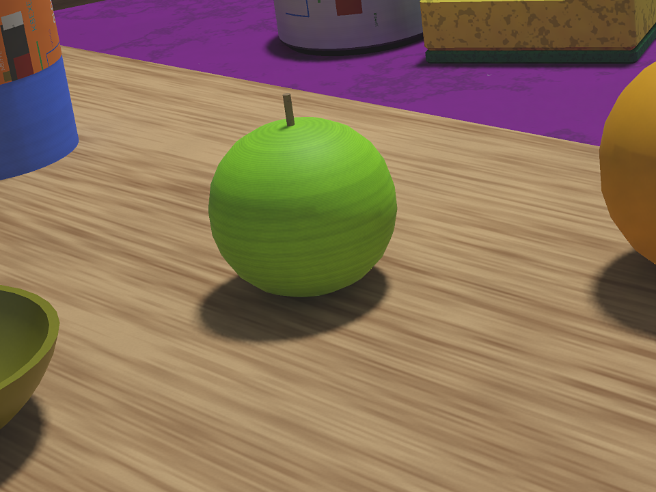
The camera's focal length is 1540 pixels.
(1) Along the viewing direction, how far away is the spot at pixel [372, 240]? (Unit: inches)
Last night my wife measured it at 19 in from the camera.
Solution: 19 in
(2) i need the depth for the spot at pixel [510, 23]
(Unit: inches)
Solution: 27.8 in
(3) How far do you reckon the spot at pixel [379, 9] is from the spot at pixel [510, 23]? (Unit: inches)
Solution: 2.9 in
